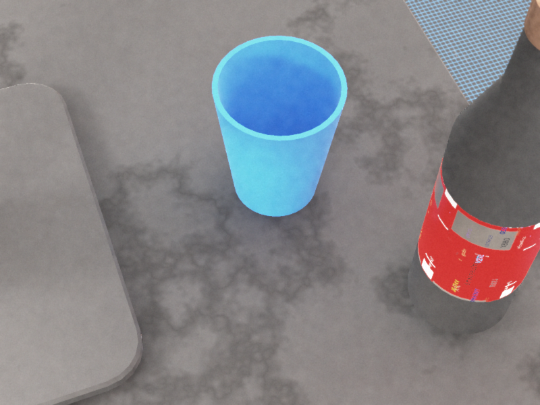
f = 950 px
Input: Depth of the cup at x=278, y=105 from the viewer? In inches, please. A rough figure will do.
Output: 22 in.
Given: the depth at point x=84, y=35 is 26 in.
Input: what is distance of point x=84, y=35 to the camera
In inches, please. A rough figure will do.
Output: 26 in.
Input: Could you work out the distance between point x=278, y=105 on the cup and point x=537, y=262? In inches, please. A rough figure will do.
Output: 7 in.
